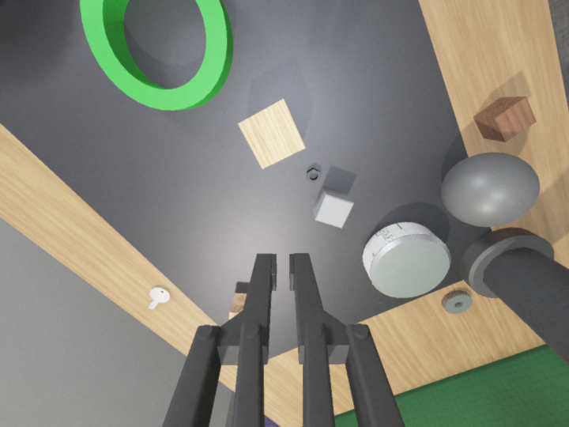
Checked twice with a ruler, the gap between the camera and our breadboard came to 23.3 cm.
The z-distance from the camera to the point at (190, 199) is 25.7 cm.
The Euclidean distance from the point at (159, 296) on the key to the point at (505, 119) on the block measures 41.7 cm.
